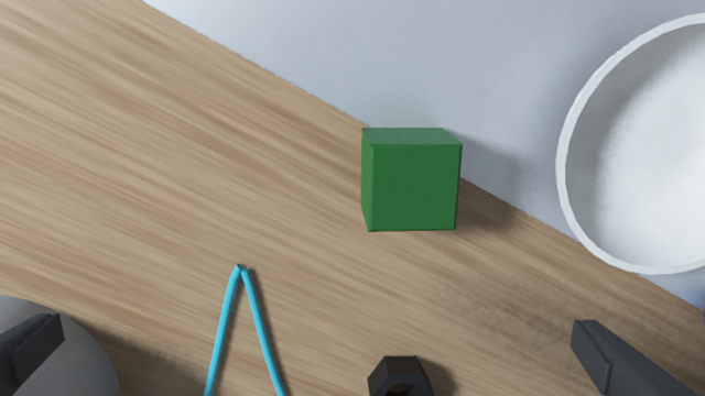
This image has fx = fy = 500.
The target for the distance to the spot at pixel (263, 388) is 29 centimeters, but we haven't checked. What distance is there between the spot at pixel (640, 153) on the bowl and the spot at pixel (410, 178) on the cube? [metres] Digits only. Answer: 0.105
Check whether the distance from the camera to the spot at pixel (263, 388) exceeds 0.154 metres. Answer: yes
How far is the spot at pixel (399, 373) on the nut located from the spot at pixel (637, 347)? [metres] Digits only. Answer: 0.118
